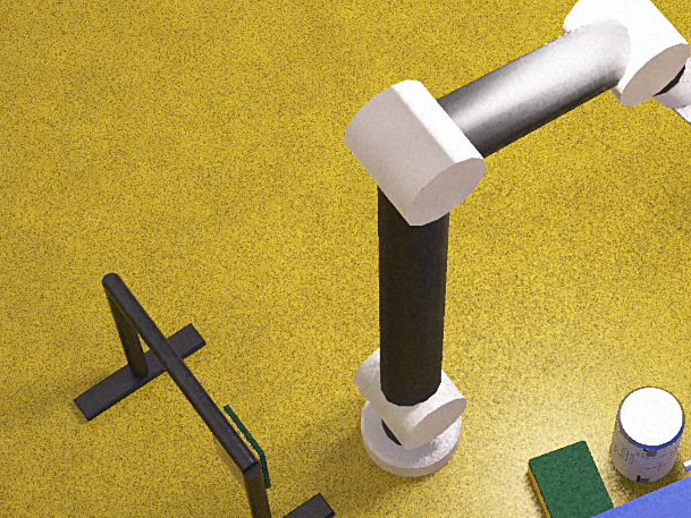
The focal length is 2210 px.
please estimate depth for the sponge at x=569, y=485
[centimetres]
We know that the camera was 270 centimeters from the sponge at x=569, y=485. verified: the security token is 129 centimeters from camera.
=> 270 centimeters
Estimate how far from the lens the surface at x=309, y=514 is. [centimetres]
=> 272 centimeters
